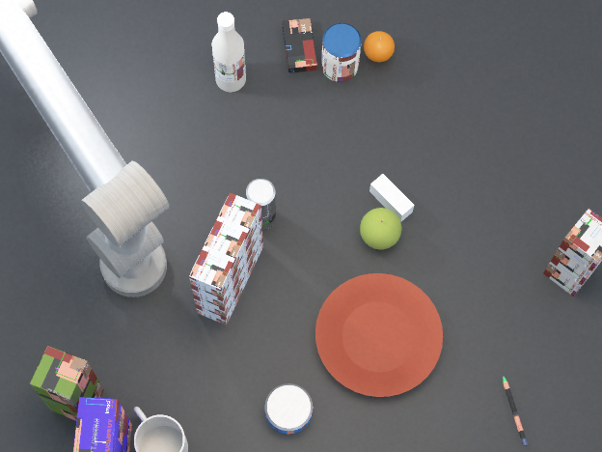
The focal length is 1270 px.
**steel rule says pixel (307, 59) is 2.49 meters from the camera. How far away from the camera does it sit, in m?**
2.49 meters

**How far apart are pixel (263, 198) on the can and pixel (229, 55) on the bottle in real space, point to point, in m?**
approx. 0.29 meters

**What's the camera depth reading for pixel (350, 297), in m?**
approx. 2.33 meters

